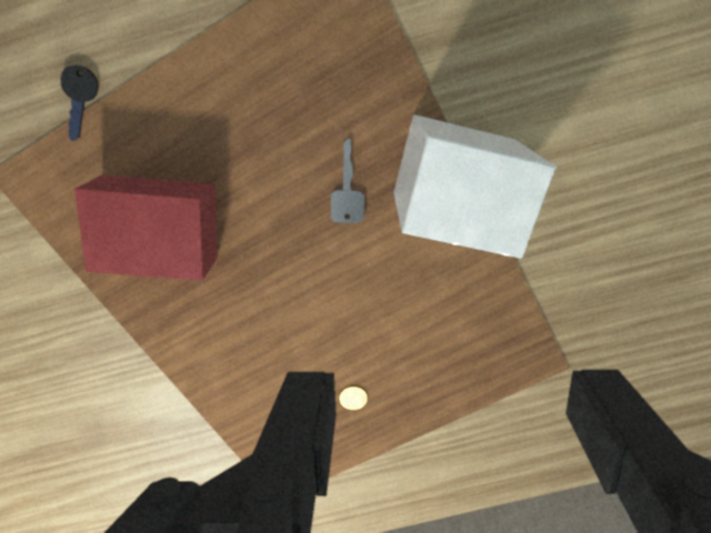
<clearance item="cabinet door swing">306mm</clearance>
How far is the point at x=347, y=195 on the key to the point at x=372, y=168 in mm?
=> 25mm
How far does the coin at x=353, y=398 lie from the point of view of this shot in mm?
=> 409mm
